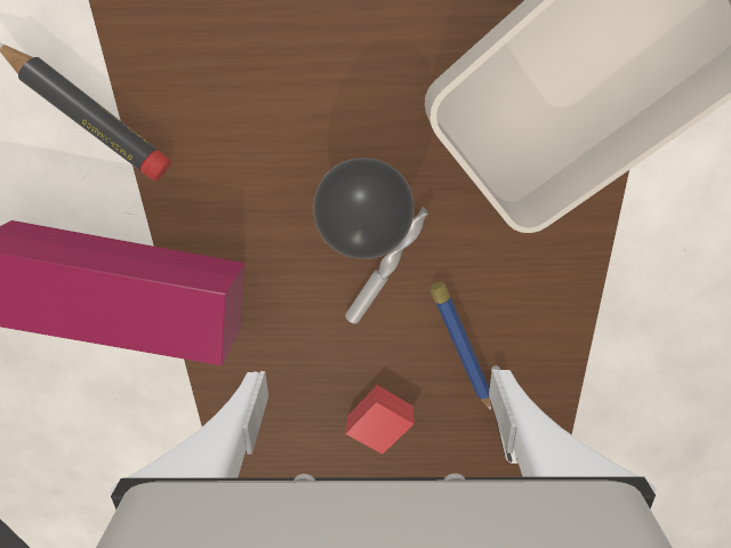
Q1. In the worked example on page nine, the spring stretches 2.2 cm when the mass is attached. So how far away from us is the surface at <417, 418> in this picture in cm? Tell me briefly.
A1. It's about 37.5 cm away.

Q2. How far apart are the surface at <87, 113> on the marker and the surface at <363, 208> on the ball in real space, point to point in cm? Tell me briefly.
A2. Looks like 16.5 cm.

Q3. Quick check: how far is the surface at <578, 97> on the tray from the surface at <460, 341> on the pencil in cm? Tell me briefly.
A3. It's about 16.7 cm.

